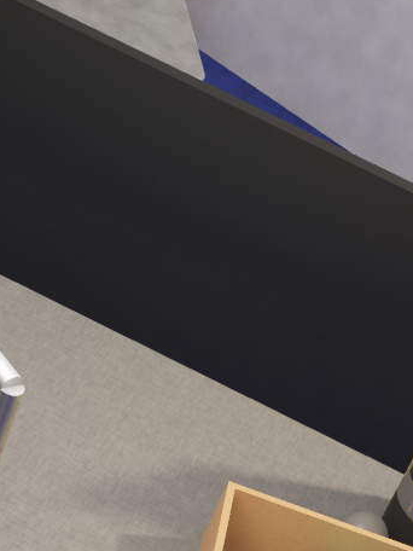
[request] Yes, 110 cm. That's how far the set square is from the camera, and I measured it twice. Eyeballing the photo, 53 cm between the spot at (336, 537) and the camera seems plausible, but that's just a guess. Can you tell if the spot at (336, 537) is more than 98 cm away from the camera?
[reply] yes
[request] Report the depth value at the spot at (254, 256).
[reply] It's about 204 cm away.
